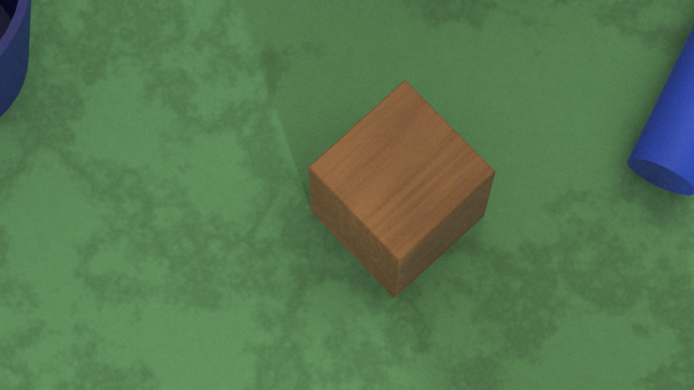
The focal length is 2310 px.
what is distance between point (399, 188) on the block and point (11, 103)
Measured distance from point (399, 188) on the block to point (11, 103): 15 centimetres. 15 centimetres
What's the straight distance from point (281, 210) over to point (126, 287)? 5.8 centimetres
